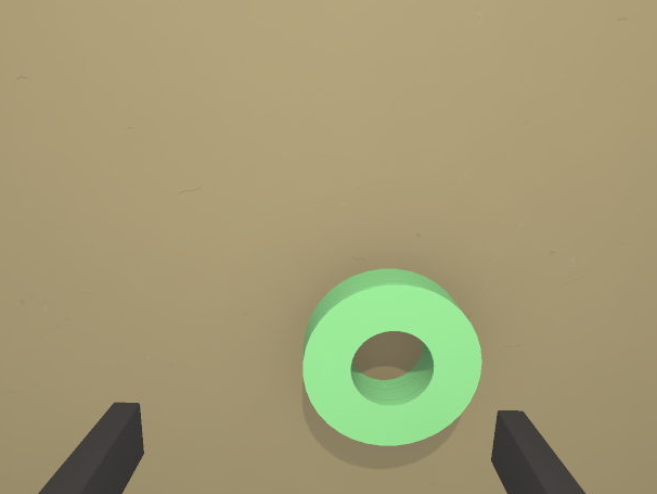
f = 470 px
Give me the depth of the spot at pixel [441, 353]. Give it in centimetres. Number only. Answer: 18
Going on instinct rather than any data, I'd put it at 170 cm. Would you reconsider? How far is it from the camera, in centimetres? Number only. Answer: 18
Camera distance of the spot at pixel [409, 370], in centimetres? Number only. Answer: 20.3
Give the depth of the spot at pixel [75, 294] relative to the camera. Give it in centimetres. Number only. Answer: 19.1
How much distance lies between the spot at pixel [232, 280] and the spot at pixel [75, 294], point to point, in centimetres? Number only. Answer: 6.4
